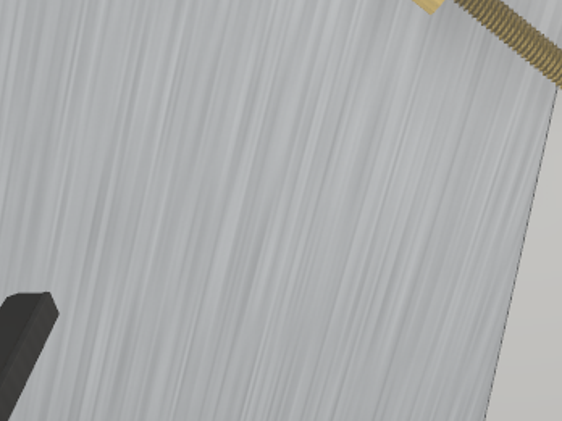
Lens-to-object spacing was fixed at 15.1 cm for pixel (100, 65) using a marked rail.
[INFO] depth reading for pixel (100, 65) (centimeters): 15.1
